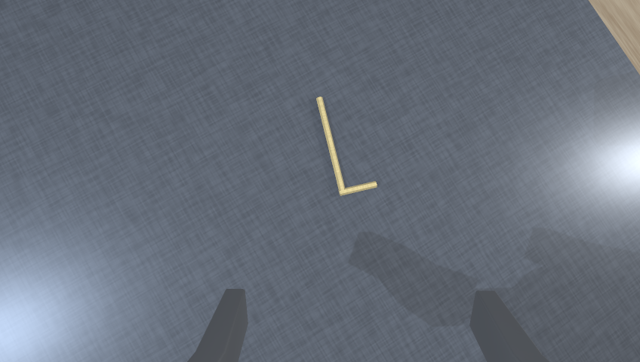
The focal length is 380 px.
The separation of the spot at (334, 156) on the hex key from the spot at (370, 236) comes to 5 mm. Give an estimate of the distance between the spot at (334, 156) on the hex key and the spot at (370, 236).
About 5 centimetres, going by the photo. Is 5 mm a typo?

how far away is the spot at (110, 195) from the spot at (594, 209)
Around 28.3 centimetres.

